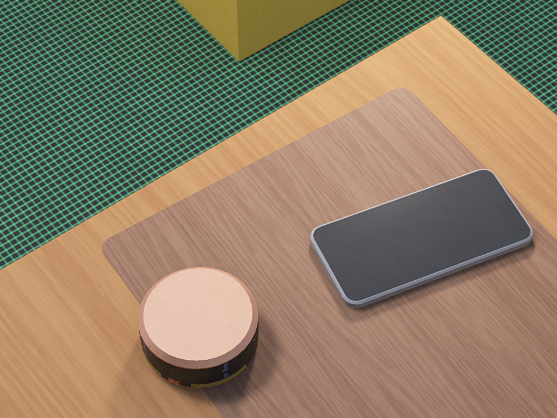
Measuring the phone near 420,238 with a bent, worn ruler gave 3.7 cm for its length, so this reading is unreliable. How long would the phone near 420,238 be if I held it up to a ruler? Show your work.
Depth ≈ 106.1 cm
Endpoints: (326, 271), (514, 202)
Size in the image = √((514 - 326)² + (271 - 202)²) = 200 px
Focal length ≈ 1400 px
Physical size = depth · size in the image / focal length = 106.1 · 200 / 1400 = 15.2 cm
